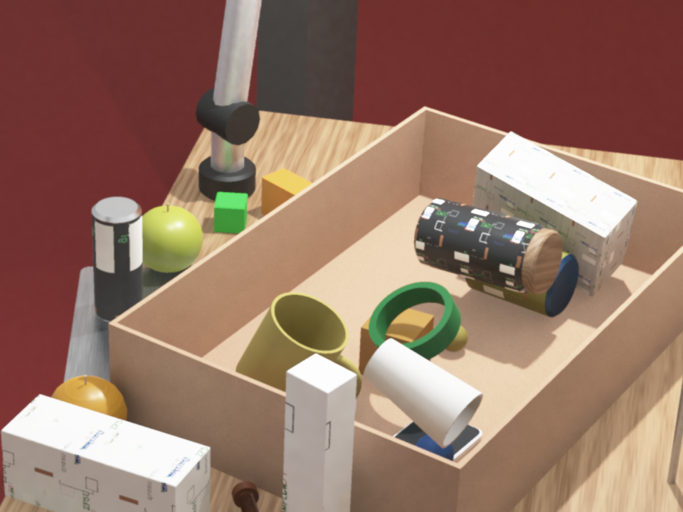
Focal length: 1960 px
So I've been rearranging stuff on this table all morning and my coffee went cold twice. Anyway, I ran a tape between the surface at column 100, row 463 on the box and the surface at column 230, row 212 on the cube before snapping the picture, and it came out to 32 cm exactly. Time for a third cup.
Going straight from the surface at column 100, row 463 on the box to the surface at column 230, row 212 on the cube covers 32 cm.
